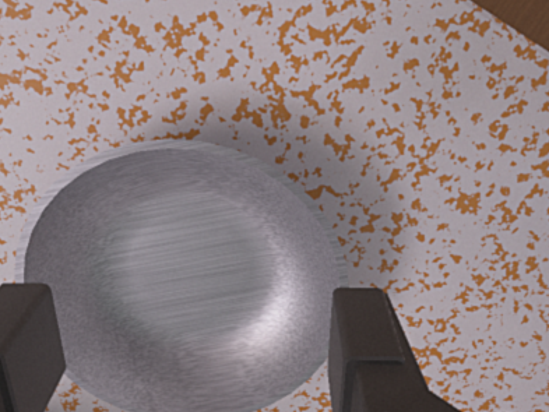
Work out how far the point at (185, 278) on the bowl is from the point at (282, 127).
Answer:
3 in
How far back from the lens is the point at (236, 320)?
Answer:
9 in
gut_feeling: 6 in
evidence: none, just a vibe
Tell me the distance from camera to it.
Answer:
9 in
